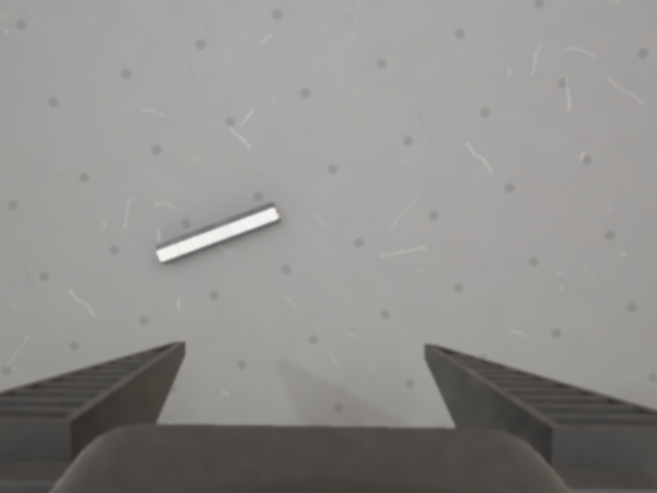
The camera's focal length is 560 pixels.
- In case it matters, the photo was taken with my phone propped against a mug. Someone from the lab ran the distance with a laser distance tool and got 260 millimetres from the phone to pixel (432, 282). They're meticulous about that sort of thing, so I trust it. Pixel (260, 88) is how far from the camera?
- approximately 243 millimetres
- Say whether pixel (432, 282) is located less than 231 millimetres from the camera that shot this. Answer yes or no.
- no
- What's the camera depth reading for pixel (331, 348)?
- approximately 263 millimetres
